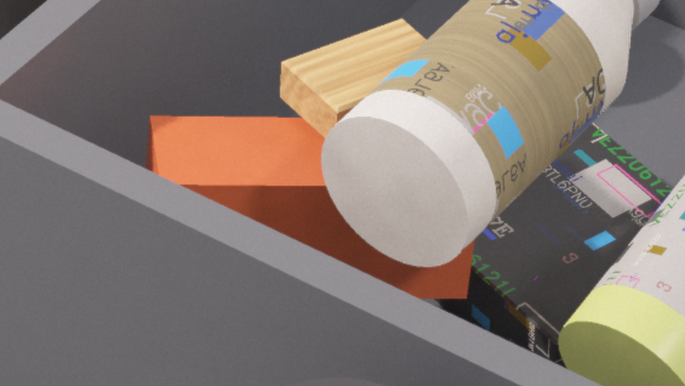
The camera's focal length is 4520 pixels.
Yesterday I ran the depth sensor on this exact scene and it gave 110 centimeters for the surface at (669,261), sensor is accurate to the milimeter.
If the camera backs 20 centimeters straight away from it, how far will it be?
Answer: It works out to 130 centimeters.
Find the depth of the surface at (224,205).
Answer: It's 117 centimeters away.
